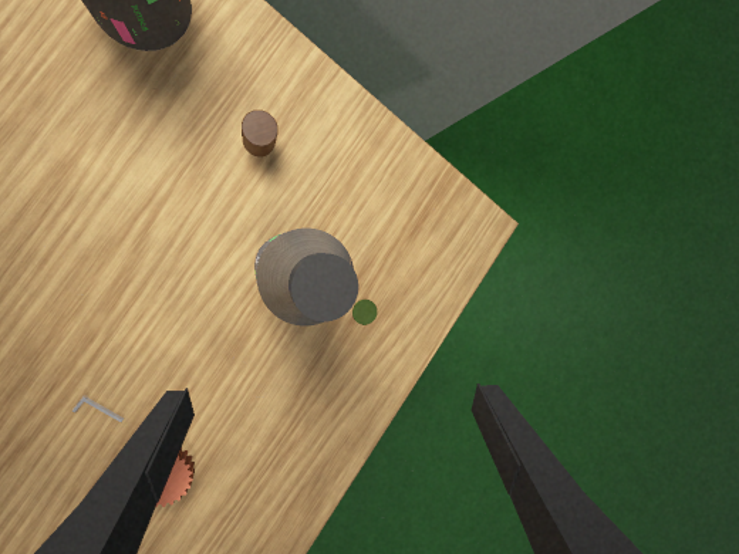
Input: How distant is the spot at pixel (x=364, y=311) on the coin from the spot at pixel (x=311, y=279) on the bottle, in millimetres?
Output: 193 millimetres
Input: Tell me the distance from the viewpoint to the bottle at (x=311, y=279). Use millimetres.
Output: 153 millimetres
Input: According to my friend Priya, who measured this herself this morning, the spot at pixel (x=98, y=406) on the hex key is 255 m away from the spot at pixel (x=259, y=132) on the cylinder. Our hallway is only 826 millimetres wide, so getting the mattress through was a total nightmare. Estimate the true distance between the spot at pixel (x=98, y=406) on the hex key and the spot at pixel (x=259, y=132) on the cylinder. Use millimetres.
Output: Roughly 255 millimetres. The 255 m figure must have the wrong number or unit.
